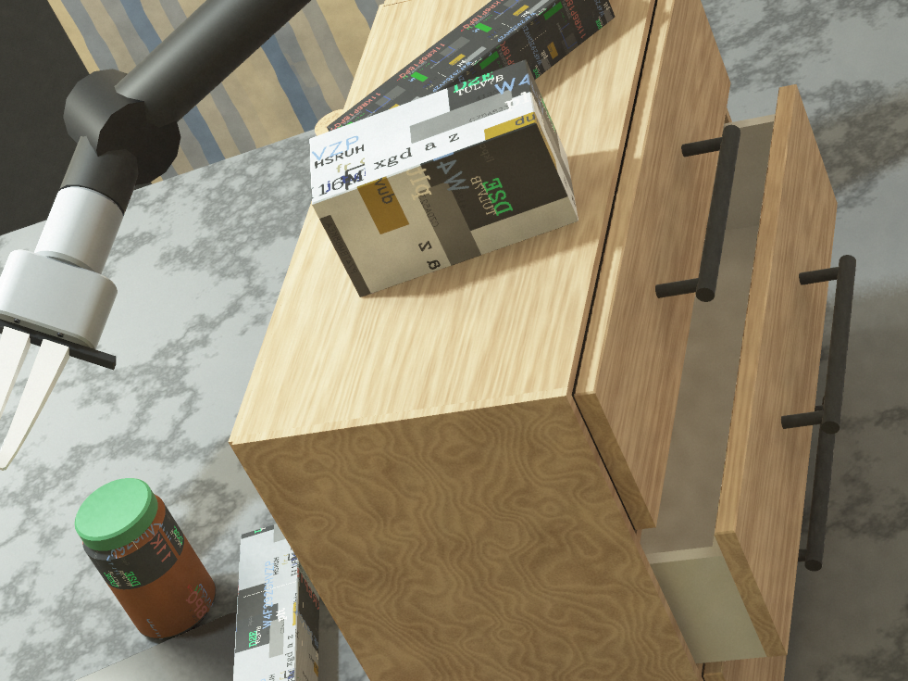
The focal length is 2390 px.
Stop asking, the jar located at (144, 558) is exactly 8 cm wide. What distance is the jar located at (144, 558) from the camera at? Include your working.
Real span = 8.0 cm (from the question)
Opposite edges: (107, 583), (183, 533)
Apparent span = sqrt((183 - 107)^2 + (583 - 533)^2) = 91 px
Distance = focal length * real span / apparent span = 2390 * 8.0 / 91 = 210.1 cm
